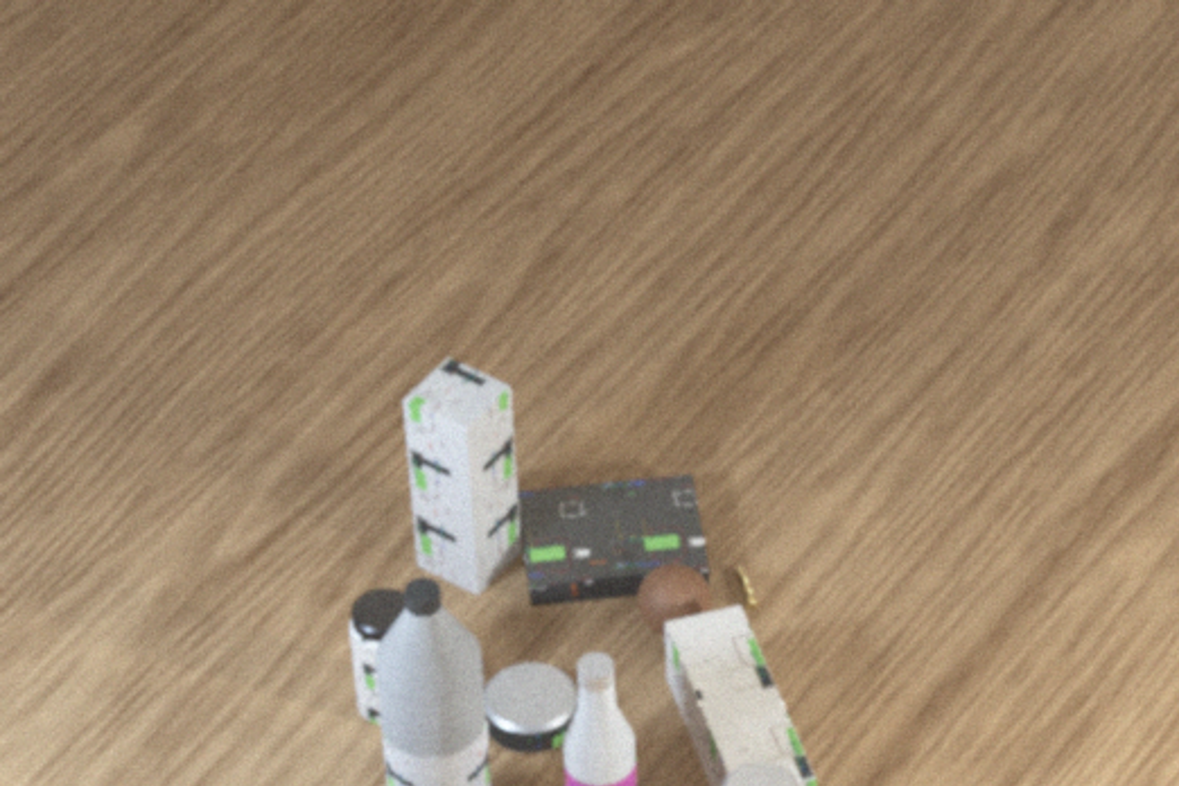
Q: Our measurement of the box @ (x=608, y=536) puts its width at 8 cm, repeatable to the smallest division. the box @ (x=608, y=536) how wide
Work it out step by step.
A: True size ≈ 8.0 cm (your figure)
So the width is 8.0 cm.
